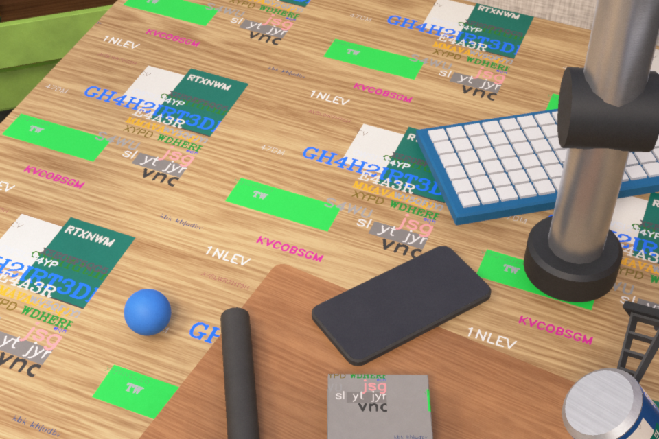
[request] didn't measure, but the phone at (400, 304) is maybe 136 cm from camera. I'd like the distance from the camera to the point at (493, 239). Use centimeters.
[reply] approximately 107.2 centimeters
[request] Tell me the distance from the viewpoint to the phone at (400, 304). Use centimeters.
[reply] approximately 100.1 centimeters
